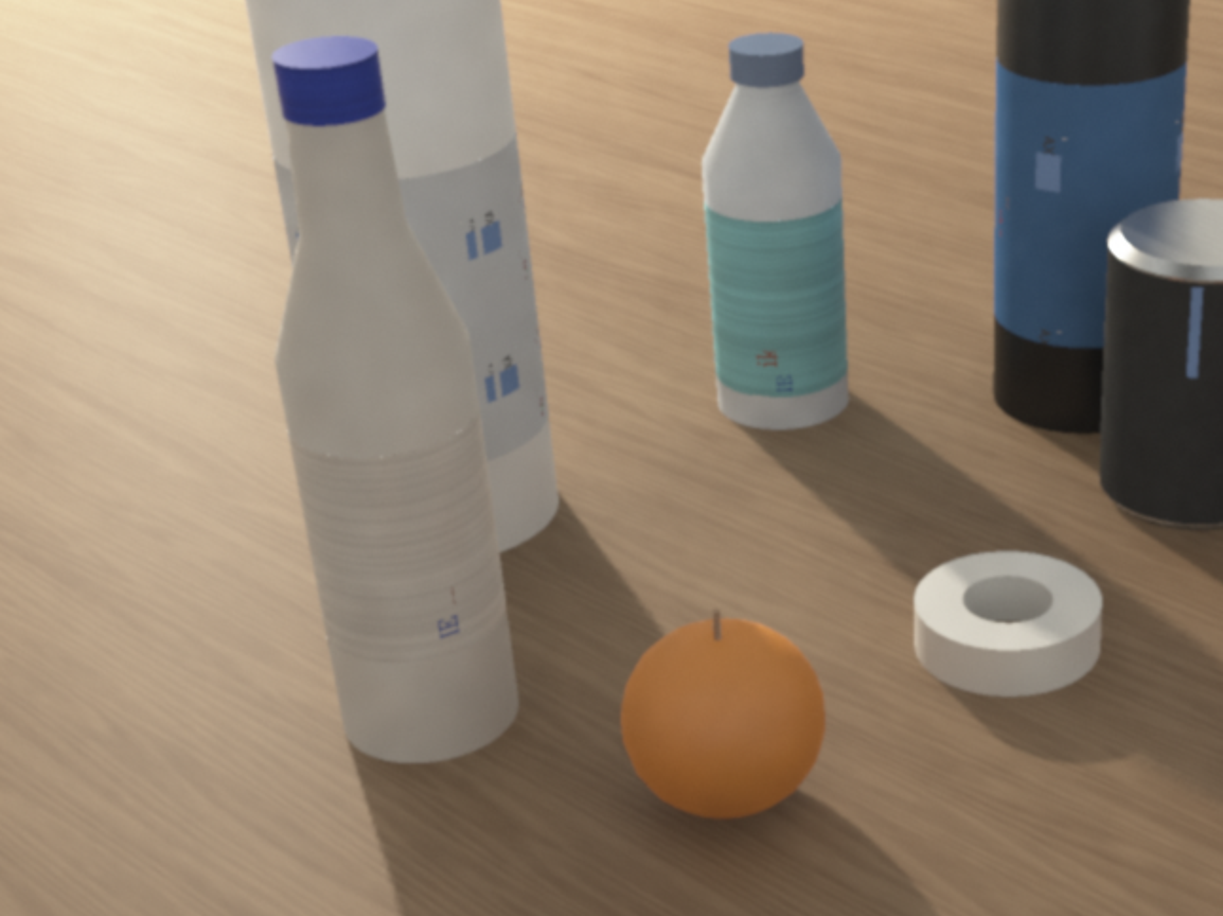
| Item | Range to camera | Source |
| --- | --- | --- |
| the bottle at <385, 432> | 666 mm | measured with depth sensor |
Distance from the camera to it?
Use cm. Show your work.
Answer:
Distance from the camera ≈ 66.6 cm (given)
Answer: 66.6 cm
